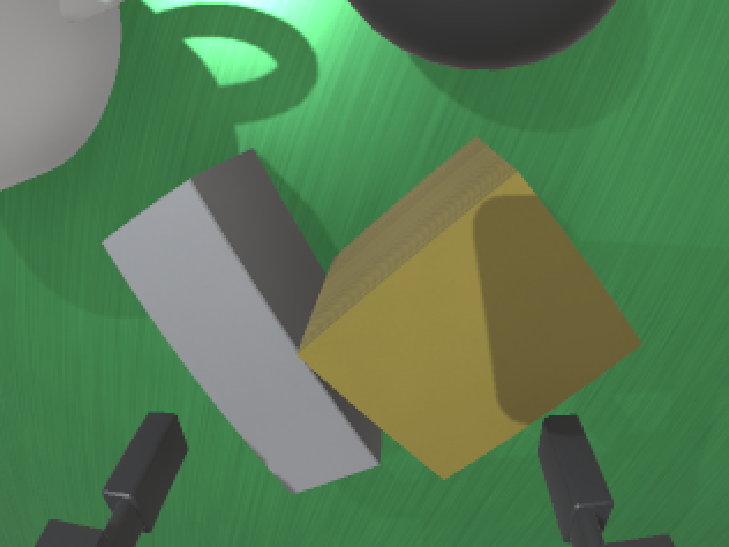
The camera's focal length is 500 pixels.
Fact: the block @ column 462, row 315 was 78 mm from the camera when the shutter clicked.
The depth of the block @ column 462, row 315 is 78 mm.
